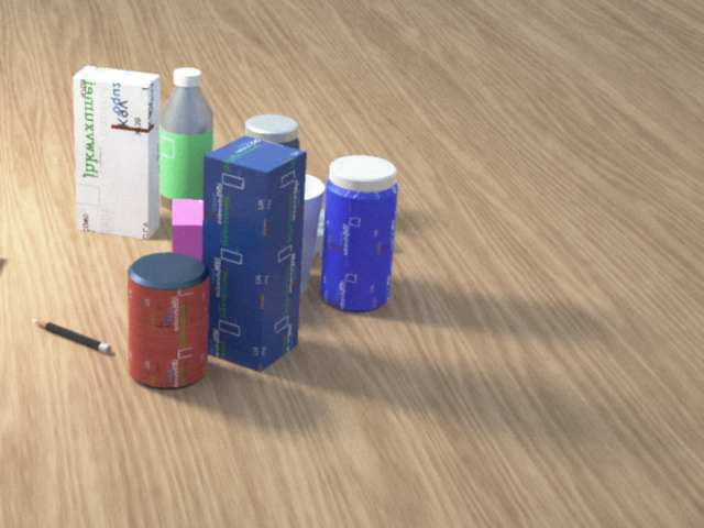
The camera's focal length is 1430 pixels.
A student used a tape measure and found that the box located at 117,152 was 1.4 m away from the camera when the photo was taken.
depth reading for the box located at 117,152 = 1.4 m
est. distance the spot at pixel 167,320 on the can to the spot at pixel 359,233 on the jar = 0.2 m
